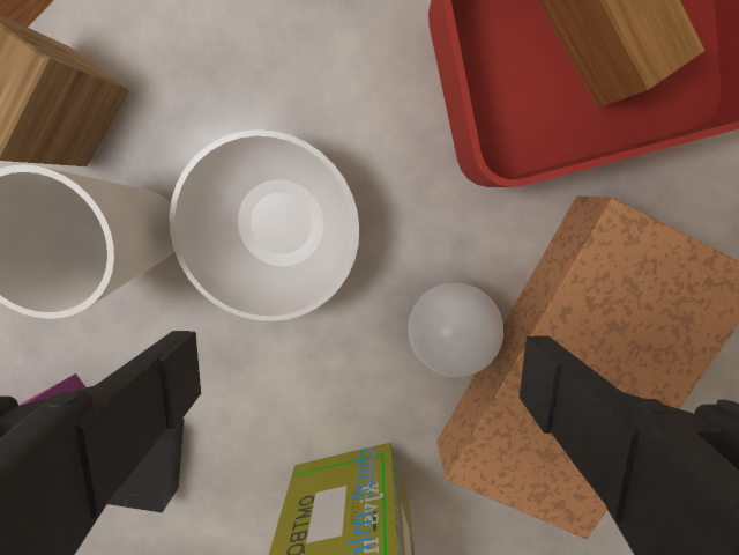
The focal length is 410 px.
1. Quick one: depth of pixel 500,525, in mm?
312 mm
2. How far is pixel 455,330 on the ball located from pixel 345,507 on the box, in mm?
129 mm
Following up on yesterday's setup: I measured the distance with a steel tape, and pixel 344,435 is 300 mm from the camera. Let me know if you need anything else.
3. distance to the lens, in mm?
300 mm
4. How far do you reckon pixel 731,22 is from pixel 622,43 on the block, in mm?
89 mm
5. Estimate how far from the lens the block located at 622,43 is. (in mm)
197 mm
